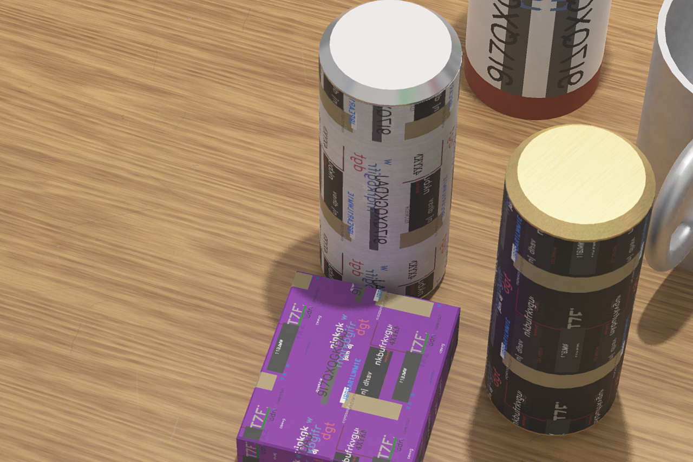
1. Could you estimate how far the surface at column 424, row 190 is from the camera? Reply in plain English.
81.9 cm from the camera.
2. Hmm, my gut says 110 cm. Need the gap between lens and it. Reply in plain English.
I'd say 81.9 cm.
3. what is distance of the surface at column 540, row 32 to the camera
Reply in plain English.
89.7 cm from the camera.
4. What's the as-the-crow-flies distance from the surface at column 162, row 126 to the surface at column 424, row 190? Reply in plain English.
I'd say 16.5 cm.
